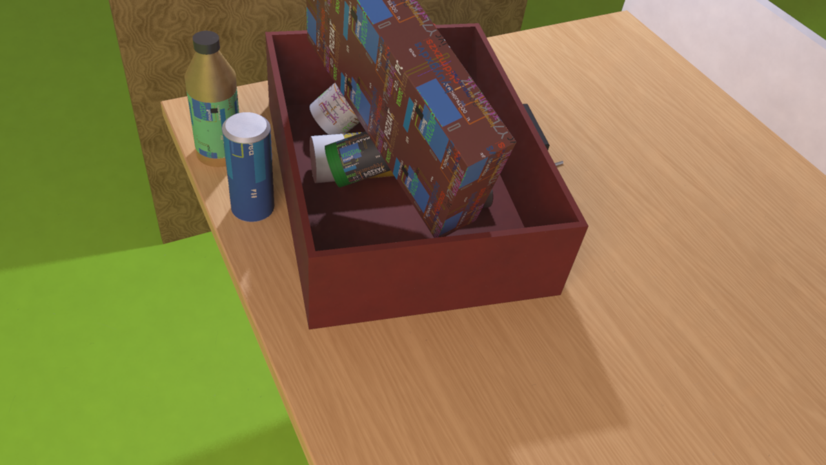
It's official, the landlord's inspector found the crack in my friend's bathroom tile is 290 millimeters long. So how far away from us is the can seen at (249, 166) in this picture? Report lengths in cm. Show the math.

Physical span ≈ 5.2 cm
Endpoints: (226, 169), (272, 164)
Apparent span = sqrt((272 - 226)^2 + (169 - 164)^2) = 46 px
Focal length ≈ 730 px
Distance from the camera = focal length * physical span / apparent span = 730 * 5.2 / 46 = 82.5 cm
